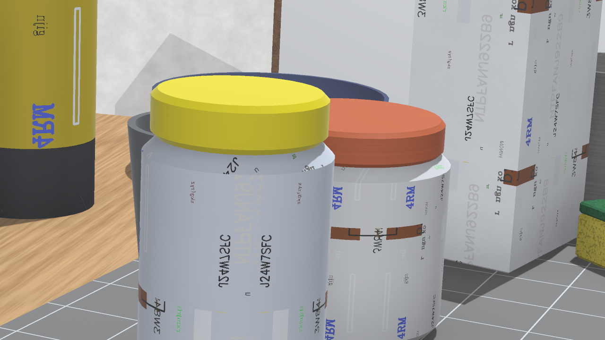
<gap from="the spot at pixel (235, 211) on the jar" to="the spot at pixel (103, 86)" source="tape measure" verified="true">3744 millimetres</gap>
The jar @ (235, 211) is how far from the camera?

454 millimetres

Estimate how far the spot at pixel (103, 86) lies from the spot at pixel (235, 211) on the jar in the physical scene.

3744 millimetres

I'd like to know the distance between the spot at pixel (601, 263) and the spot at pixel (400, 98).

1899 millimetres

